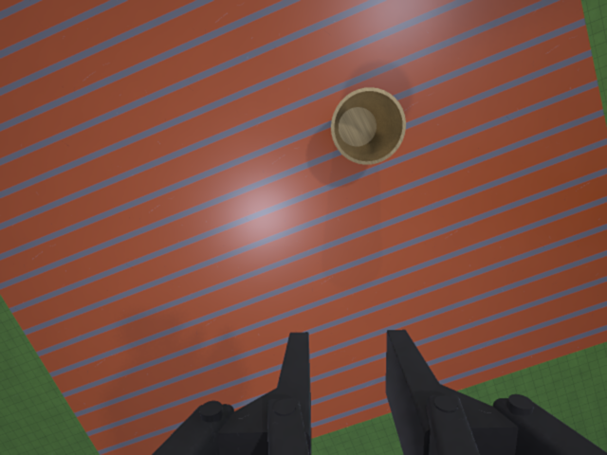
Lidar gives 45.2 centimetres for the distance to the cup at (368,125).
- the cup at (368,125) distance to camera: 45.2 centimetres
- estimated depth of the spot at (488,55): 43.8 centimetres
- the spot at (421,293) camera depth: 50.6 centimetres
